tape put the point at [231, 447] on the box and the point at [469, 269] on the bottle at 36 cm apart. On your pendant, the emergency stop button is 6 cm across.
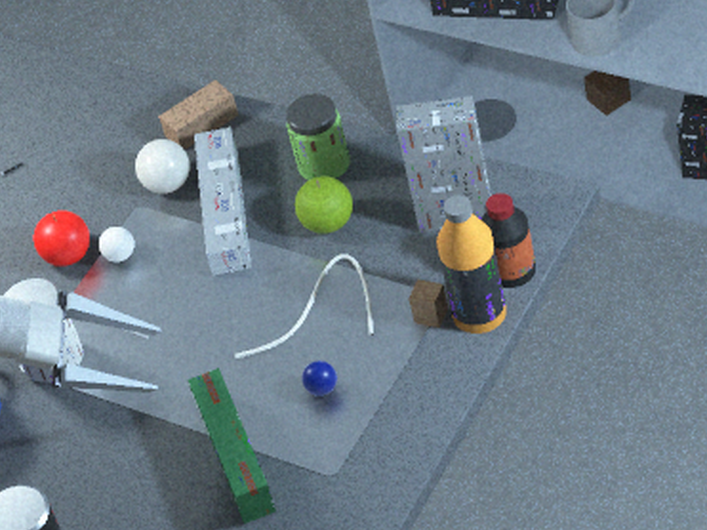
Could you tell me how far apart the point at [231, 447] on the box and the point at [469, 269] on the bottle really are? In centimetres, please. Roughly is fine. 36
